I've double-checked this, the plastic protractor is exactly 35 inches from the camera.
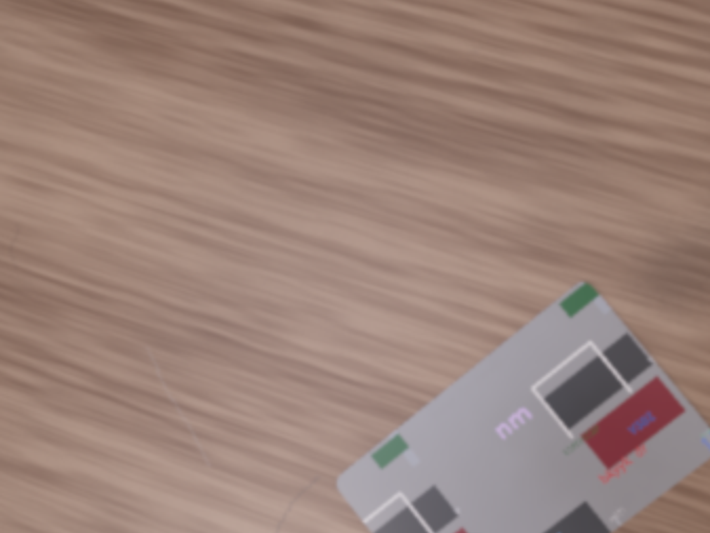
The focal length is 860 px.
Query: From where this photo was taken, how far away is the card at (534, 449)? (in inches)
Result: Looks like 8.5 inches.
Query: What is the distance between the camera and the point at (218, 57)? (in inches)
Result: It's roughly 9.3 inches from the lens.
